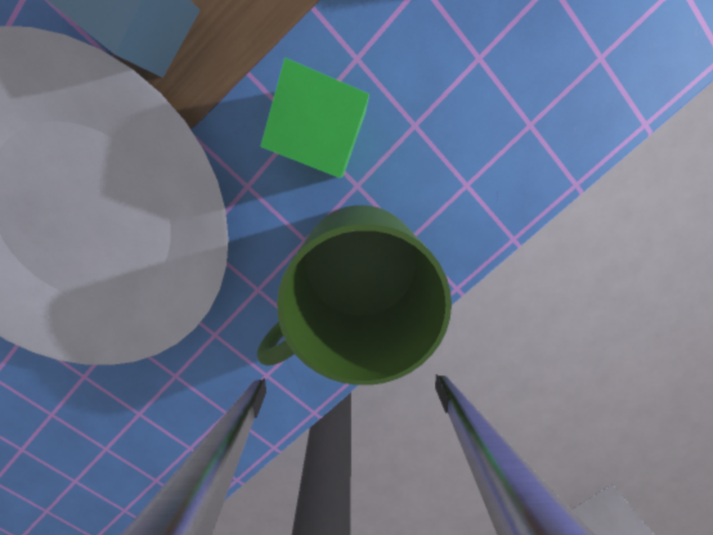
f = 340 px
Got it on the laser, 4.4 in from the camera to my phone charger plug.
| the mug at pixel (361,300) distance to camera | 10.2 in. |
